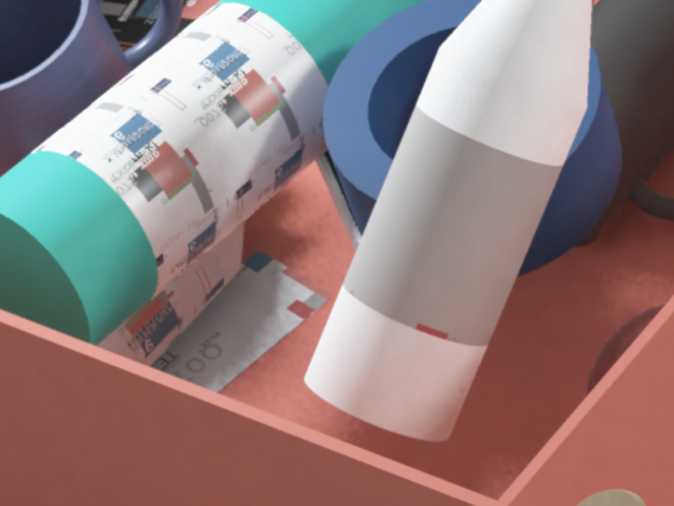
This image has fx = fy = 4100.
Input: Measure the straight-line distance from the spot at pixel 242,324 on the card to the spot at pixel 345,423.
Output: 0.09 meters
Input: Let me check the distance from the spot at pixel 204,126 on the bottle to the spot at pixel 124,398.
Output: 0.14 meters
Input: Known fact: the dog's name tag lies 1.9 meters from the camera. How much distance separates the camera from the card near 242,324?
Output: 1.78 meters
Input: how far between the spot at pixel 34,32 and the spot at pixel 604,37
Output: 0.26 meters
